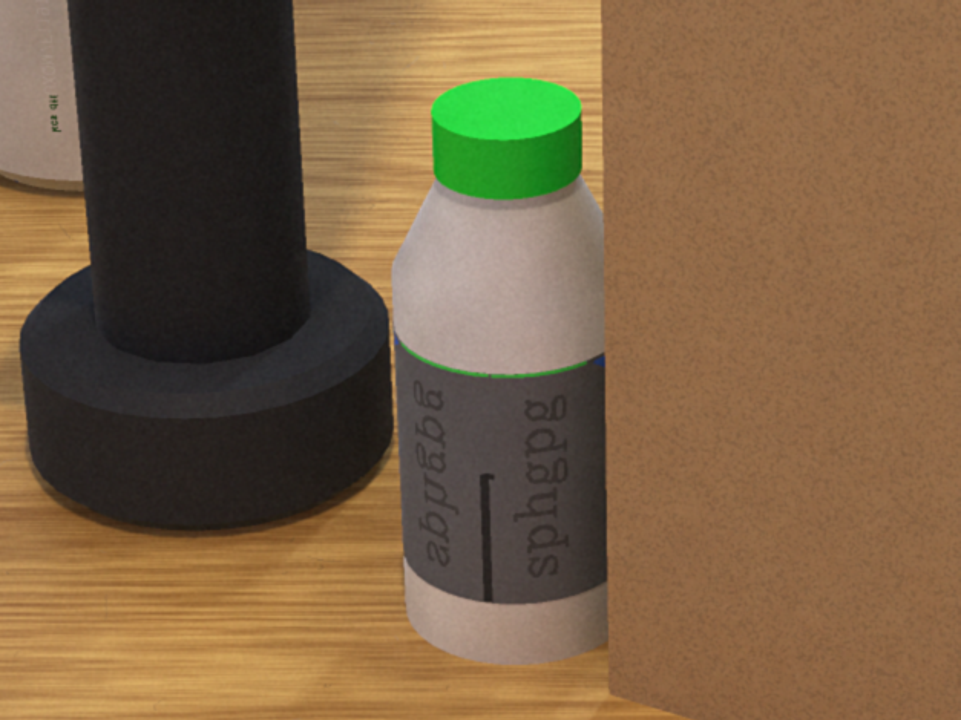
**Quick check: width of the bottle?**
Roughly 4.3cm

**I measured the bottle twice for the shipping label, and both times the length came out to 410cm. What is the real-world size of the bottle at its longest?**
I think there's been a mix-up: it looks like 12.2cm, not 410cm.

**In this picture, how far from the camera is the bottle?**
Roughly 73.3cm

